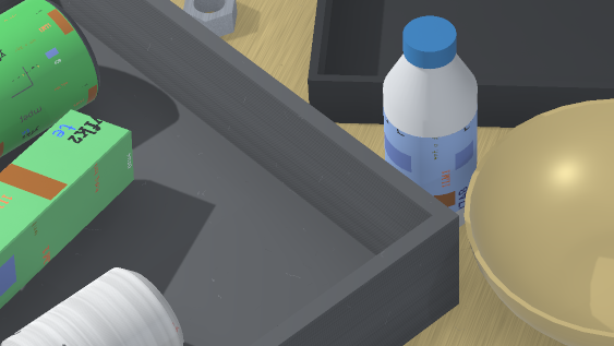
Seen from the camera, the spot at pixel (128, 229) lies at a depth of 133 centimeters.
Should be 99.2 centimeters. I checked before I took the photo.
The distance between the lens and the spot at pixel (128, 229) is 99.2 centimeters.
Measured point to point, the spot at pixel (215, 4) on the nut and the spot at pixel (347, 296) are 25 centimeters apart.
